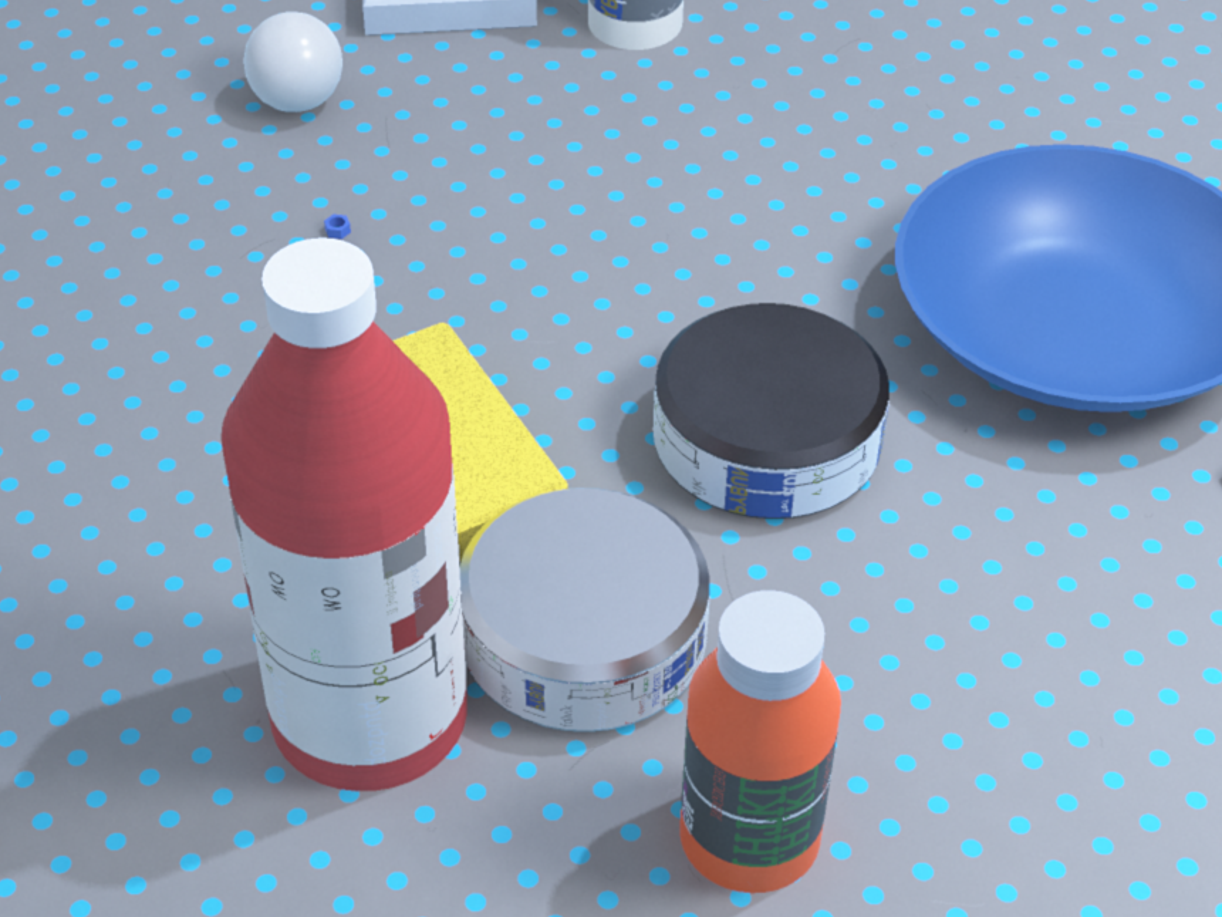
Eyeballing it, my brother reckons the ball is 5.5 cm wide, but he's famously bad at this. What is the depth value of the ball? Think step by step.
True size ≈ 4.1 cm
Opposite edges: (258, 27), (327, 96)
Size in pixels = √((327 - 258)² + (96 - 27)²) = 98 px
Focal length ≈ 2160 px
Distance = focal length × true size / size in pixels = 2160 × 4.1 / 98 = 90.4 cm
